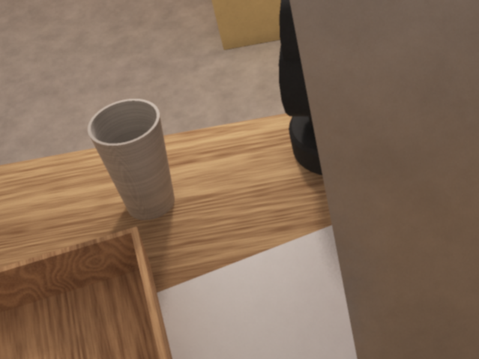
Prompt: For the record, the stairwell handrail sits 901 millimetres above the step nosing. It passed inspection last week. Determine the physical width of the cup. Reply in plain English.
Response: I'd put it at 63 millimetres.

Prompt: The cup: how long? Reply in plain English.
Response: Looks like 127 millimetres.

